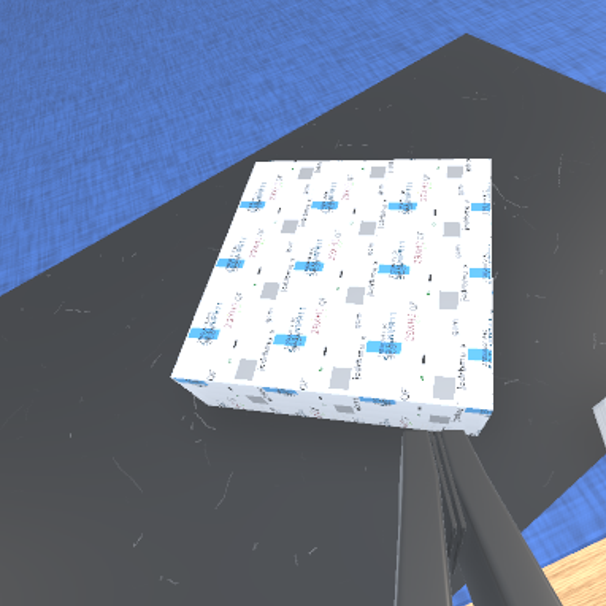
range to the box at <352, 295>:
22.1cm.
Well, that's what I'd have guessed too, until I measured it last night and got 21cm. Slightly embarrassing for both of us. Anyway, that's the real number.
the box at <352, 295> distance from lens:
21cm.
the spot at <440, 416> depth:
17.7cm.
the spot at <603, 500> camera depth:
15.9cm.
